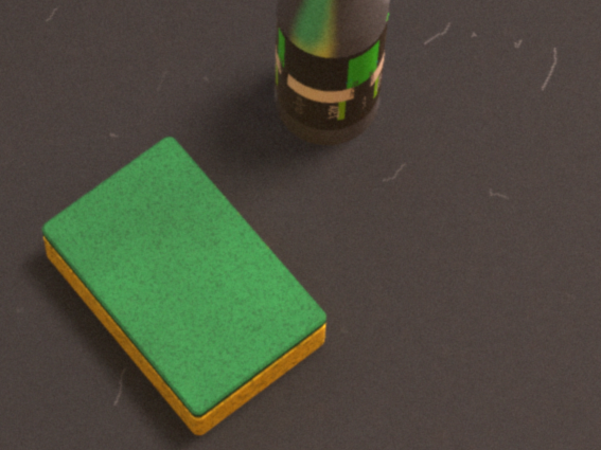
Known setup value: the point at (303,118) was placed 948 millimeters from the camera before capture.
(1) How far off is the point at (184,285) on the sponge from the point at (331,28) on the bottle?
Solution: I get 107 millimeters.
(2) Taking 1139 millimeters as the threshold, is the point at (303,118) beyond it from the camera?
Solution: Nope.
